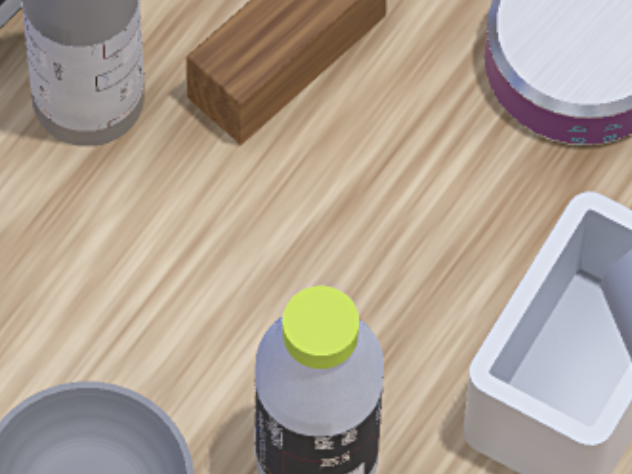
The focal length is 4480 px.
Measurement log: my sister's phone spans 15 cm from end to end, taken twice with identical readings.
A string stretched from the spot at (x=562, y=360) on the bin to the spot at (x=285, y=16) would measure 19 cm.
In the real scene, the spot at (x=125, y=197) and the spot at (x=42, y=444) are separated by 12 cm, point to point.
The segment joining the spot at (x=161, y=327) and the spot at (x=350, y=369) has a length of 16 cm.
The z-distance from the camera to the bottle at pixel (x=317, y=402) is 178 cm.
